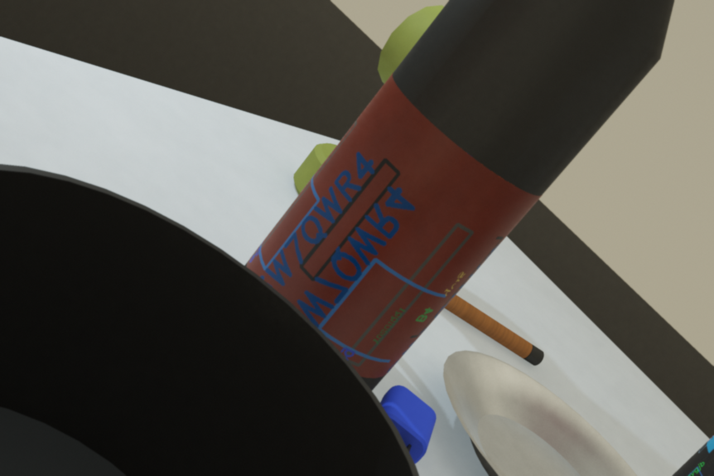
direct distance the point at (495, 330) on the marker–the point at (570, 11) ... 39.7 centimeters.
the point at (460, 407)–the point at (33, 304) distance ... 31.2 centimeters.
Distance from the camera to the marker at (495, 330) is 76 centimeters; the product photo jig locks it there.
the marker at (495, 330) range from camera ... 76 centimeters.
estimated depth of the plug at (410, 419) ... 51.7 centimeters.
